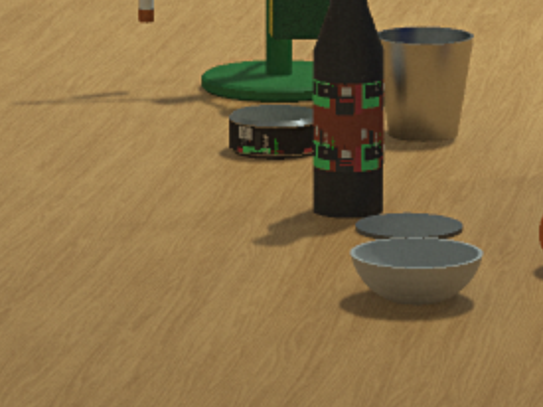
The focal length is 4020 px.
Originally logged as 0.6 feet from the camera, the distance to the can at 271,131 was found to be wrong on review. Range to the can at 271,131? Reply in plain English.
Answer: Measured from the camera, the can at 271,131 is 11.8 feet away.
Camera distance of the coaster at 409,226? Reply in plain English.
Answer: The depth at the coaster at 409,226 is 10.9 feet.
